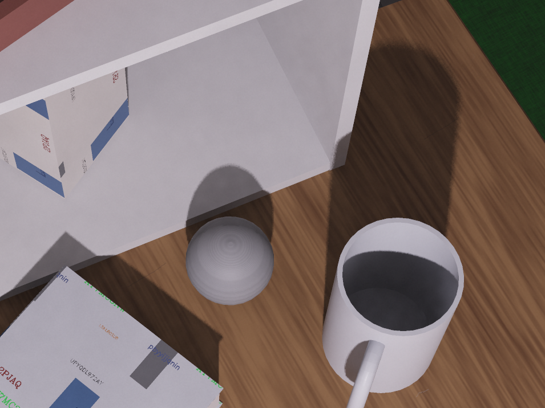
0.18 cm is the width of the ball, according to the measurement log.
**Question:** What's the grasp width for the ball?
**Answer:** Roughly 5.5 cm. The 0.18 cm figure must have the wrong number or unit.

